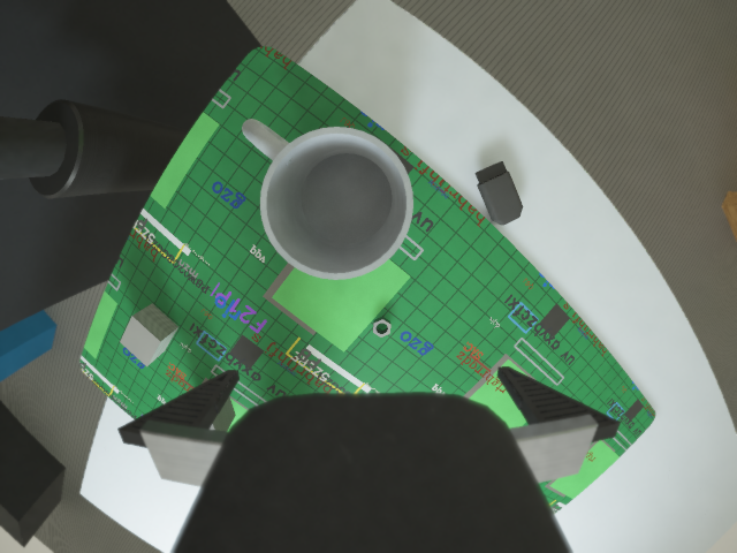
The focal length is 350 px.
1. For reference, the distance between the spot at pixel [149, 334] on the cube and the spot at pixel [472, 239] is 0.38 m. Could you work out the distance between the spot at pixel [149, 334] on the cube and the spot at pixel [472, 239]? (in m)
0.38 m
